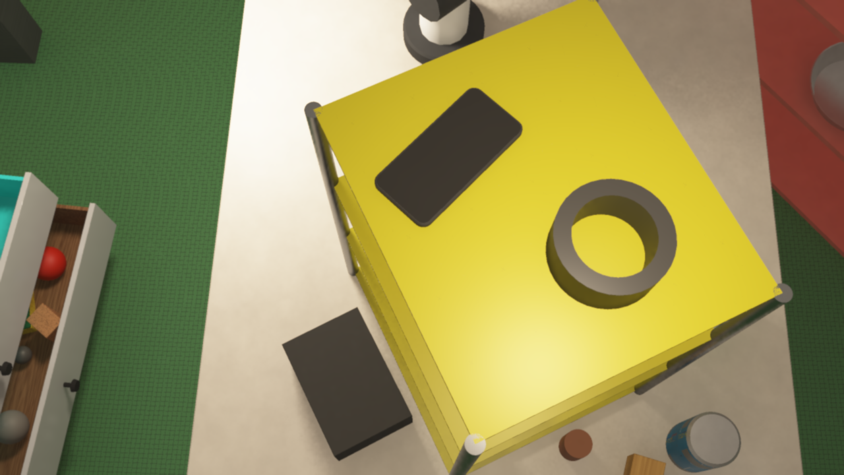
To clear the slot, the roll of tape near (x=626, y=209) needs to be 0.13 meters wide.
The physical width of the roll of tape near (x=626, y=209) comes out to 0.117 meters.
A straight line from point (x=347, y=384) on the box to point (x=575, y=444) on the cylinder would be 0.334 meters long.
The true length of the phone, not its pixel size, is 0.144 meters.
